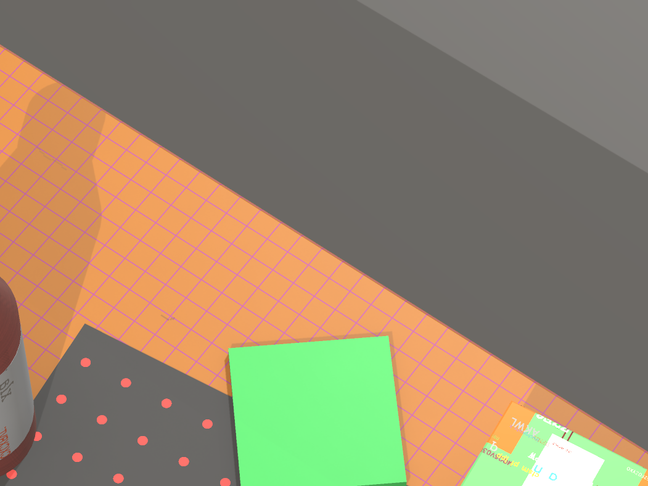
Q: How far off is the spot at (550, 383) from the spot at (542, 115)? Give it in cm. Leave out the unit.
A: 29.2
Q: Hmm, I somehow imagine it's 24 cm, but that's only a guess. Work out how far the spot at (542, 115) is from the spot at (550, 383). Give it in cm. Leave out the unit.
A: 29.2
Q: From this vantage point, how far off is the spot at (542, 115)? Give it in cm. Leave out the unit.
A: 150.8
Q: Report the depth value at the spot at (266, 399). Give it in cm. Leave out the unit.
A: 112.2
